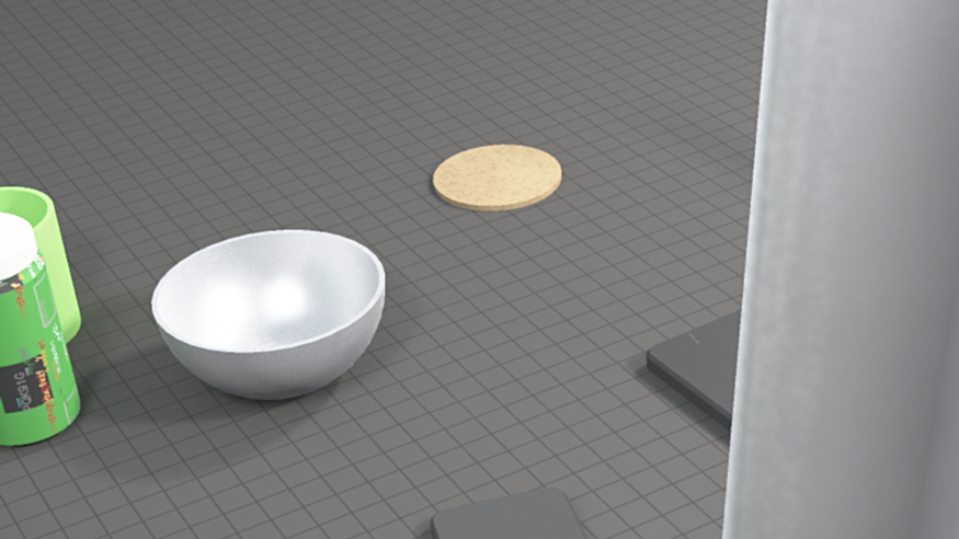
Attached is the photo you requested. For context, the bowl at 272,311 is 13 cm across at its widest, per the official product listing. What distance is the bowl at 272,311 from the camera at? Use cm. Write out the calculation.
True span ≈ 13.0 cm (as stated)
Opposite edges: (153, 314), (380, 314)
Span in the image = 380 - 153 = 227 px
Focal length ≈ 1820 px
Depth = focal length × true span / span in the image = 1820 × 13.0 / 227 = 104.2 cm
